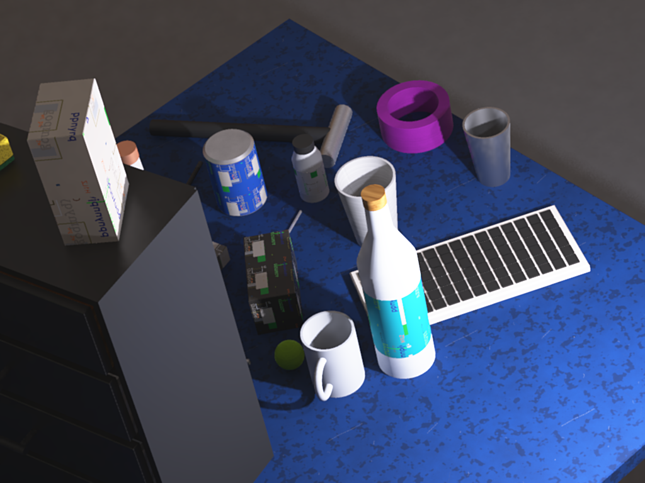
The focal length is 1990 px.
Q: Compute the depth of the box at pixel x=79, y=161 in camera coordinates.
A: 2.1 m
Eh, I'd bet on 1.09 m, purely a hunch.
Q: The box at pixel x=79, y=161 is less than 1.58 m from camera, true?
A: No
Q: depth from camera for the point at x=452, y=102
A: 4.14 m
